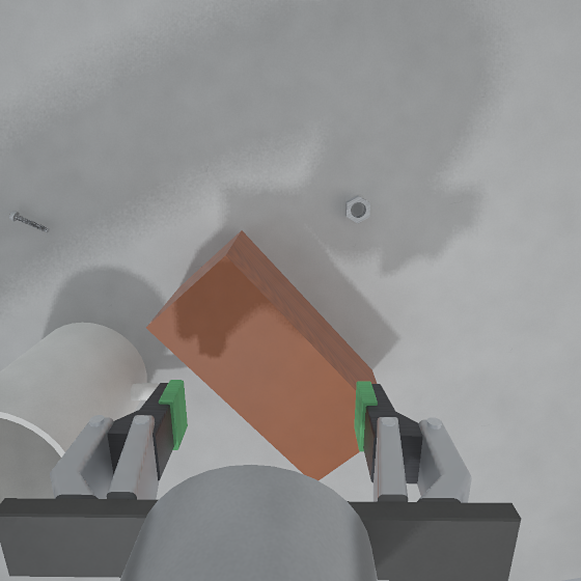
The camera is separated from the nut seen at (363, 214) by 0.241 meters.
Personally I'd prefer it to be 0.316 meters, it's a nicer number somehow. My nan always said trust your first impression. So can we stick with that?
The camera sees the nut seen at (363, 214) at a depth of 0.241 meters.
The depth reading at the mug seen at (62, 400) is 0.201 meters.
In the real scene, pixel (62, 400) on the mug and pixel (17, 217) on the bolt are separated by 0.113 meters, point to point.
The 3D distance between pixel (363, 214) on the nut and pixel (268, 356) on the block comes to 0.096 meters.
